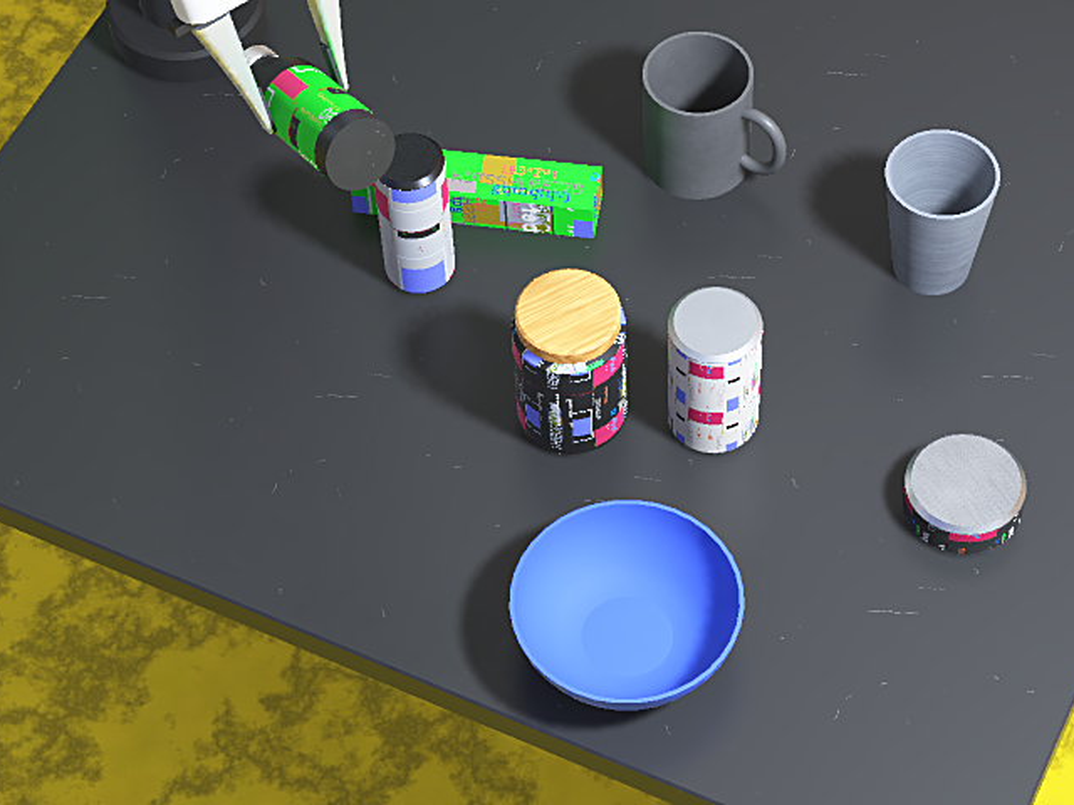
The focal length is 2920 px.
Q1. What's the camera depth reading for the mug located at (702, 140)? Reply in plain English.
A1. 2.19 m or so.

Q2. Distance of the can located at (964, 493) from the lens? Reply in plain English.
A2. The camera is 2.05 m from the can located at (964, 493).

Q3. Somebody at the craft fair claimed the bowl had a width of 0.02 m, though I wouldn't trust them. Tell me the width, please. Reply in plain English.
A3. Approximately 0.16 m.

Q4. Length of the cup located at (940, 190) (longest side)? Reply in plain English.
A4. It's about 0.12 m long.

